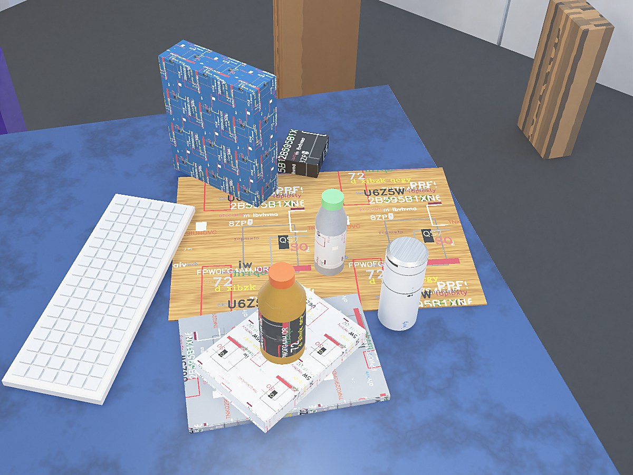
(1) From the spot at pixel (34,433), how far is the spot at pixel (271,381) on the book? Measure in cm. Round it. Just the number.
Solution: 29
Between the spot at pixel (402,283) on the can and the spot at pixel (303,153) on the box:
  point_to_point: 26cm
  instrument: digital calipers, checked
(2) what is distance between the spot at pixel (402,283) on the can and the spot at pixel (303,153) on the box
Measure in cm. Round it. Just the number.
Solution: 26
